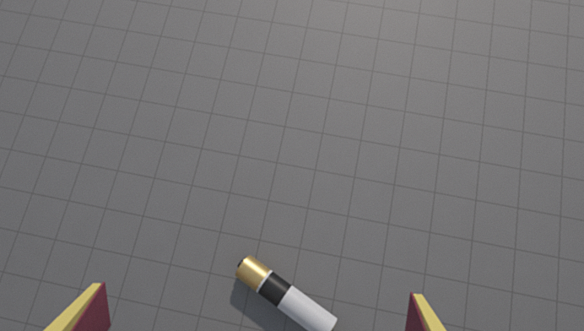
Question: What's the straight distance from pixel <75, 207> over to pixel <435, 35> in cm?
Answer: About 18.7 cm.

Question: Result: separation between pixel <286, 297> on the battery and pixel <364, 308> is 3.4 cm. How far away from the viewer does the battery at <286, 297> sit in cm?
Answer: About 18.4 cm.

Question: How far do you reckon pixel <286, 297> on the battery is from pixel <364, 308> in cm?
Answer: 3.4 cm.

